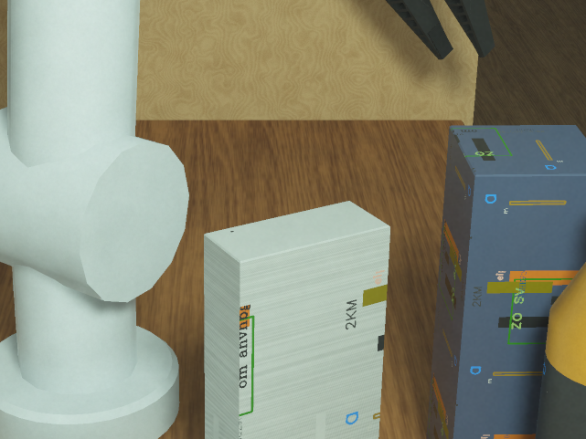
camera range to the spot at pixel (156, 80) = 130.1cm
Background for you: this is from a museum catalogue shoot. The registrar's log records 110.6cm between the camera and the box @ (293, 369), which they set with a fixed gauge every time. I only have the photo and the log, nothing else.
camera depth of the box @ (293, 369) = 110.6cm
